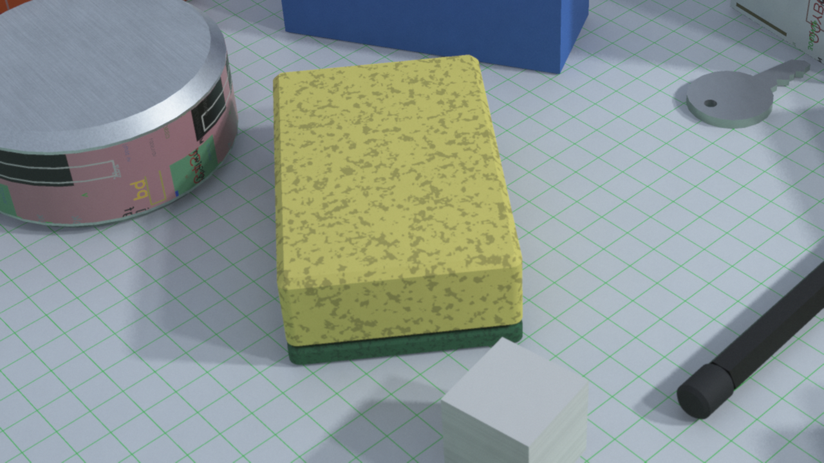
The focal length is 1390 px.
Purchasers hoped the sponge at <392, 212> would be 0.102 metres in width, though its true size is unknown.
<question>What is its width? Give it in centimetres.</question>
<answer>6 centimetres.</answer>
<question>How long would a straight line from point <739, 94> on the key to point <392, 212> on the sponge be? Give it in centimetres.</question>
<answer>13.6 centimetres.</answer>
